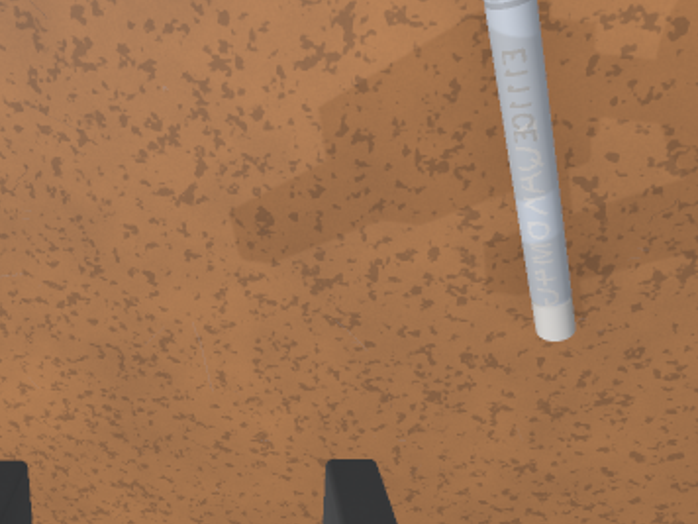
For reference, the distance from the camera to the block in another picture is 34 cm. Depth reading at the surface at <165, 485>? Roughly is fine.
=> 31 cm
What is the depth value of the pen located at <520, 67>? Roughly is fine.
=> 17 cm
